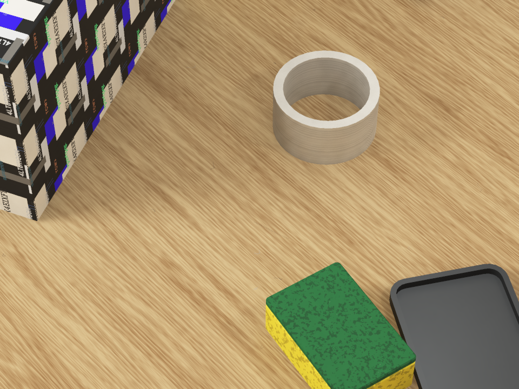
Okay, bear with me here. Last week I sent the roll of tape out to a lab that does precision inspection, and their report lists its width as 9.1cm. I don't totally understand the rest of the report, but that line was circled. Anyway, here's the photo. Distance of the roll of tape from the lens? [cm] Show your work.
Physical size: about 9.1 cm (as stated)
Edge pixels: (273, 106), (378, 108)
Size in the image = sqrt((378 - 273)^2 + (108 - 106)^2) = 105 px
Focal length: about 1450 px
Distance = focal length * physical size / size in the image = 1450 * 9.1 / 105 = 125.7 cm
